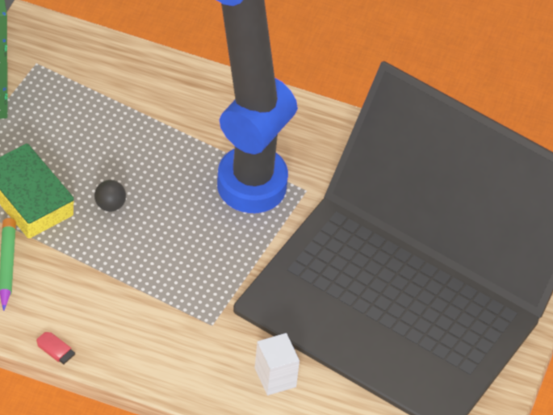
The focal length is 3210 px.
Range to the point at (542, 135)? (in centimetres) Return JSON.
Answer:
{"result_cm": 499}
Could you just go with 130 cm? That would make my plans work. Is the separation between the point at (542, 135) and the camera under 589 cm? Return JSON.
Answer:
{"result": true}
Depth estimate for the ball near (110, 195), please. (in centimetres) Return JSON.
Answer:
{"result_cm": 394}
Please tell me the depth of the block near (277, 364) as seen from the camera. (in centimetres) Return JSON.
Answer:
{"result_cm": 378}
